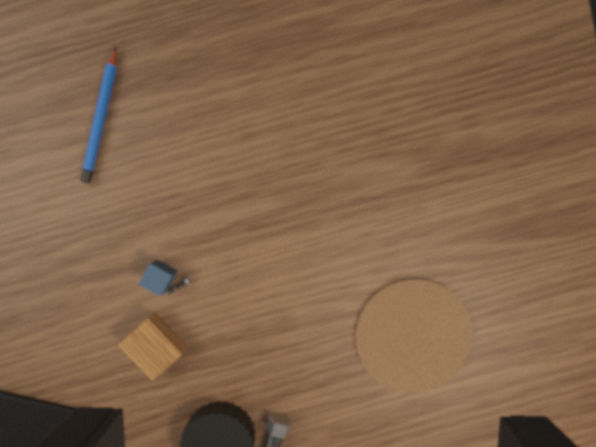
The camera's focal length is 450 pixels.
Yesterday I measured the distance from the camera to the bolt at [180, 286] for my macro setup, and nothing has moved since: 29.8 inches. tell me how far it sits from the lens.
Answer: 29.8 inches
